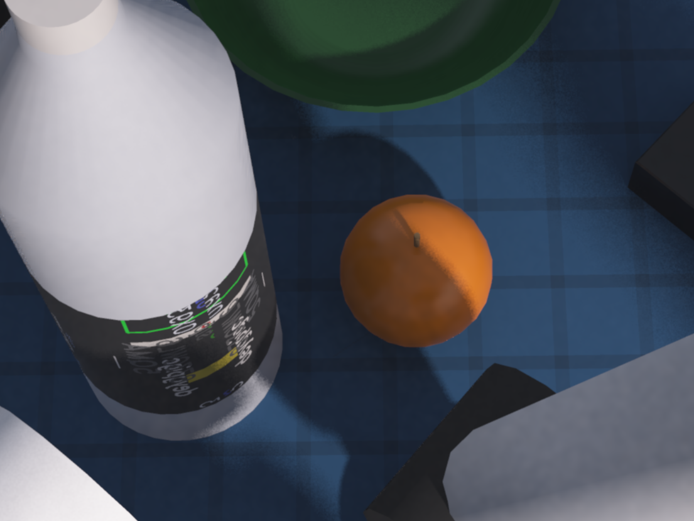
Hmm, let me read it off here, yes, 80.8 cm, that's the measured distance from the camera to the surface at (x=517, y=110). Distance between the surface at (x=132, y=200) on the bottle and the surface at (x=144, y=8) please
5.8 cm.
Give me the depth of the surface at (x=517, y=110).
80.8 cm.
